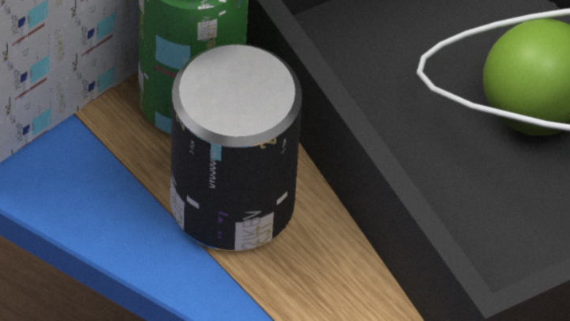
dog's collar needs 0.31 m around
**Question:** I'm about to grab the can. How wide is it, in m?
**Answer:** 0.07

